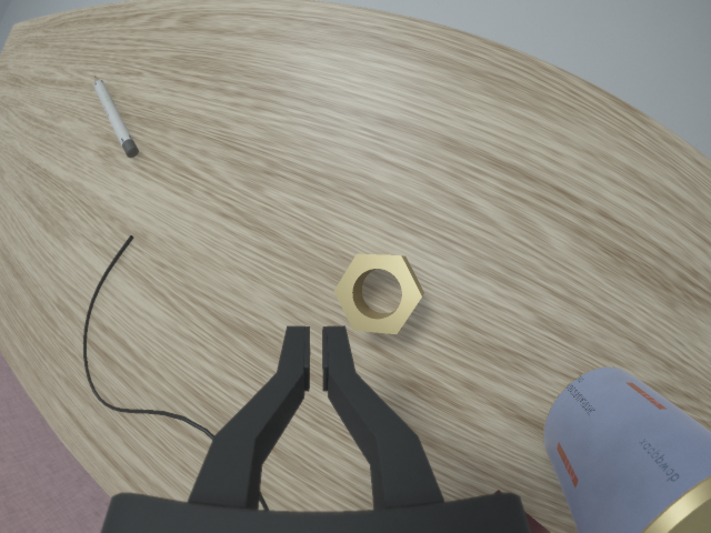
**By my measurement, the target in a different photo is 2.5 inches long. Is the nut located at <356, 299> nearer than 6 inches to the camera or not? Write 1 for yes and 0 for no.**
0

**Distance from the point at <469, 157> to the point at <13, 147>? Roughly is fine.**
22 inches

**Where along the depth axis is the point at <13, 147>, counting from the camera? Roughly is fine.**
12 inches

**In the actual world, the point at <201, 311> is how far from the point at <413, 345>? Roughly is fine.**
6 inches

